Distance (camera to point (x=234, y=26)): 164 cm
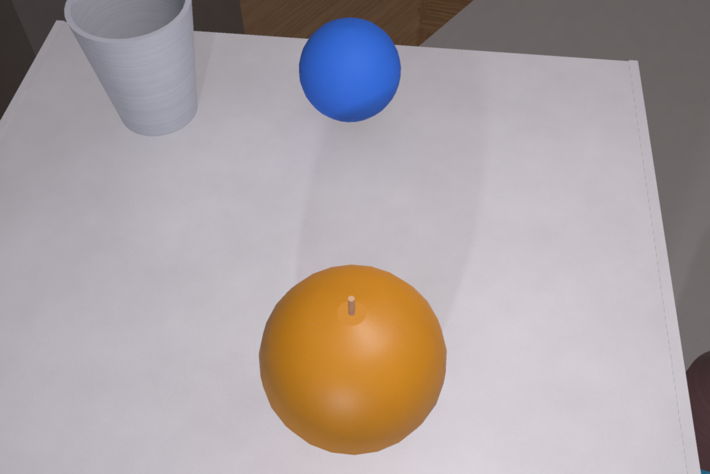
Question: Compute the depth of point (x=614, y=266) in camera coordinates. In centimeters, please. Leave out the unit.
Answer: 32.4

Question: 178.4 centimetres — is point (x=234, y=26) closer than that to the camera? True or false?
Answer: True.

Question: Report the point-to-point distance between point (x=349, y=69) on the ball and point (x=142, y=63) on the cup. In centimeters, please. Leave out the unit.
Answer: 9

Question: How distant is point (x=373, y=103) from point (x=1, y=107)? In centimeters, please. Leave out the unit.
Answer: 149.8

